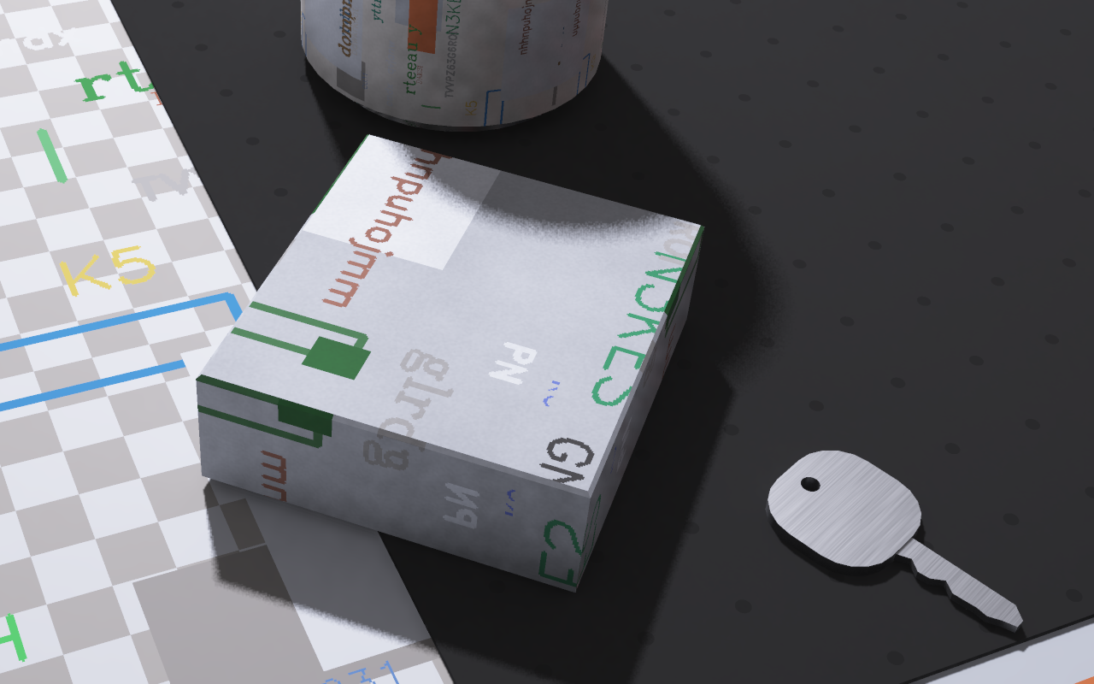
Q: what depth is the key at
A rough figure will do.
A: Around 14 inches.
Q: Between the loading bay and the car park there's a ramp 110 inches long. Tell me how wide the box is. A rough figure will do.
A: Around 3 inches.
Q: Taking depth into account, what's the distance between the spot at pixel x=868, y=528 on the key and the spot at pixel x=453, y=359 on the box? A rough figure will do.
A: Around 4 inches.
